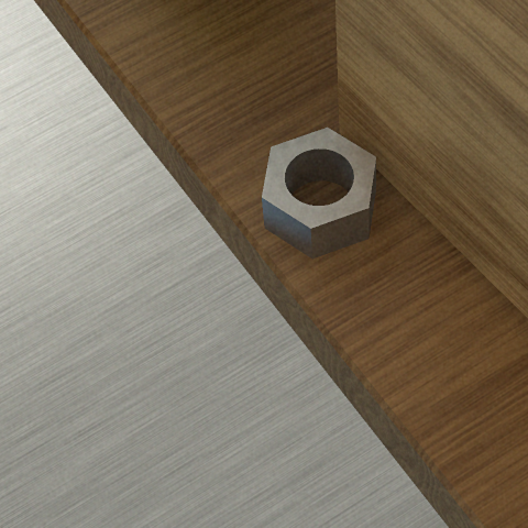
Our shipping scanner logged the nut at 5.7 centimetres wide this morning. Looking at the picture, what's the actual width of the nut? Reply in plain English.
The stated value is 5.7 centimetres.
